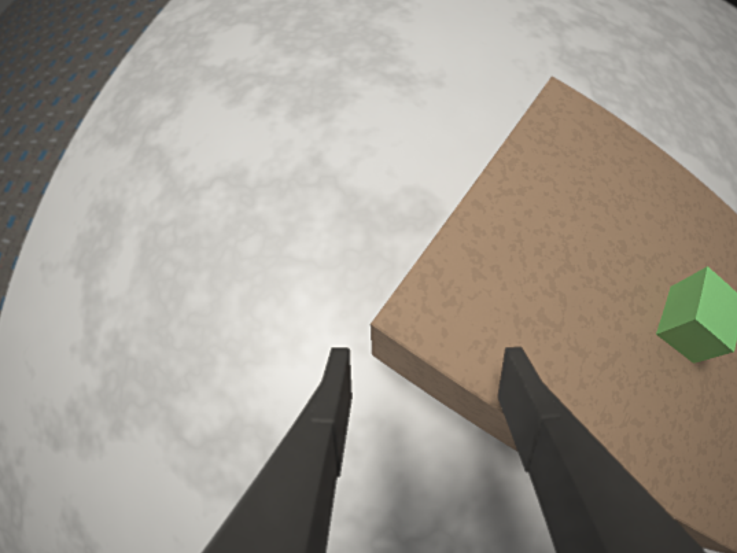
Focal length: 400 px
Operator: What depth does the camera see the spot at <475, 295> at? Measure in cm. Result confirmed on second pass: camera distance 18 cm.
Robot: 18 cm
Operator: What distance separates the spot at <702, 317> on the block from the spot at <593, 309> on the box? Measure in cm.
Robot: 5.8 cm
